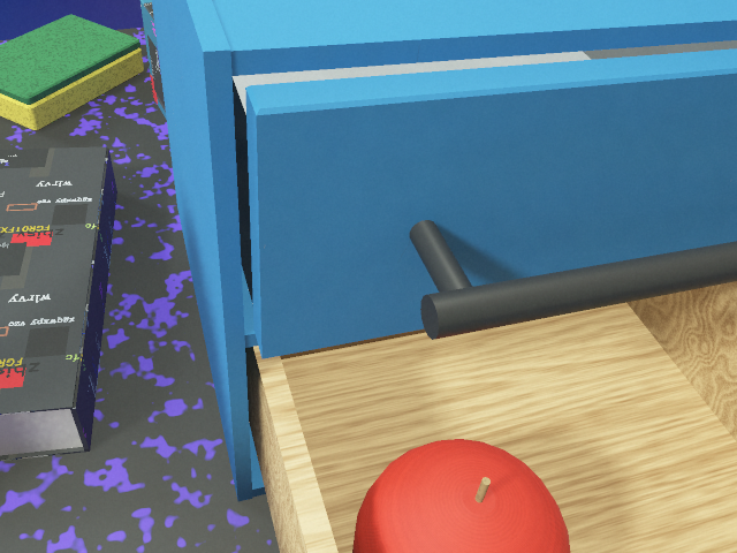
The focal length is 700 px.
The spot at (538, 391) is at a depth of 13 in.
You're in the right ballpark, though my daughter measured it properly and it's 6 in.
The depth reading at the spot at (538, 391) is 6 in.
